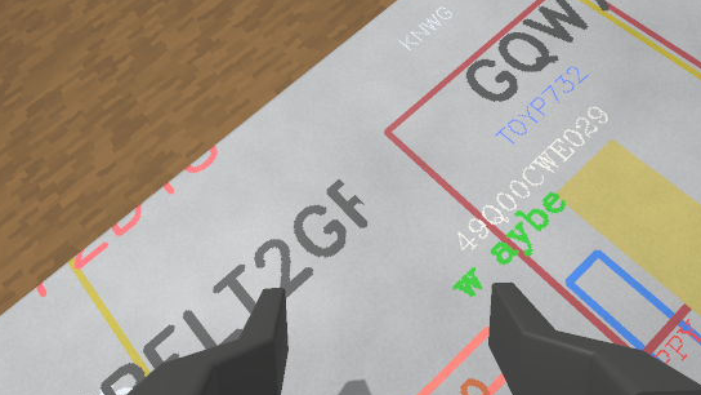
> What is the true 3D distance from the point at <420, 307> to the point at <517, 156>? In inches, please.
around 2.2 inches
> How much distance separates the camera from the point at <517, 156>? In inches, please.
around 6.5 inches
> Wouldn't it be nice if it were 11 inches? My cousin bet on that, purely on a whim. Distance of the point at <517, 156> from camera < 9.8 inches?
yes
